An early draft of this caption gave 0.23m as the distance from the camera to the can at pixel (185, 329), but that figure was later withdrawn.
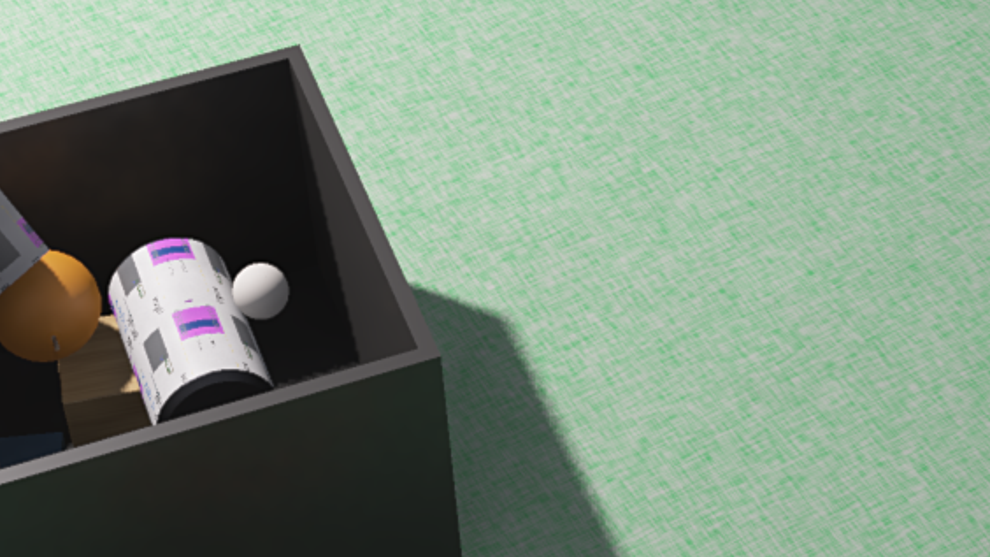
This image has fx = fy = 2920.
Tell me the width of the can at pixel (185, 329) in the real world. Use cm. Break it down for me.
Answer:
Depth ≈ 156.7 cm
Endpoints: (125, 347), (237, 307)
Span in the image = sqrt((237 - 125)^2 + (347 - 307)^2) = 119 px
Real span = depth * span in the image / focal length = 156.7 * 119 / 2920 = 6.4 cm
